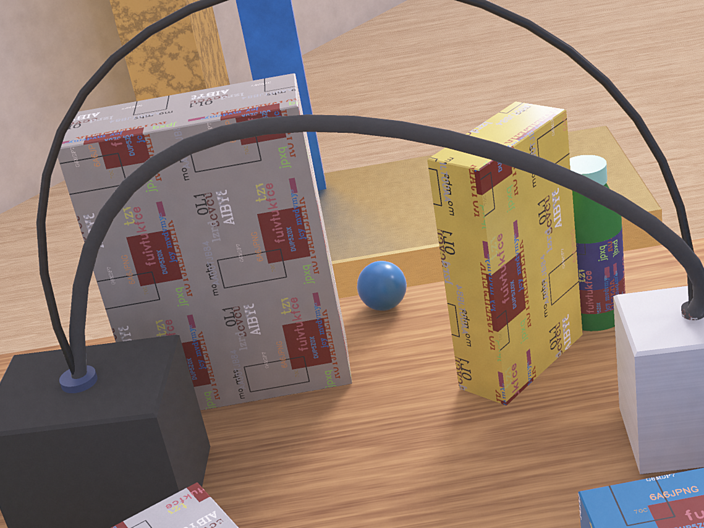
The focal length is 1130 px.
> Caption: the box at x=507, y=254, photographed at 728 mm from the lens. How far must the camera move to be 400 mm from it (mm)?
328 mm.
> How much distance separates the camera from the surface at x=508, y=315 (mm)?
746 mm.
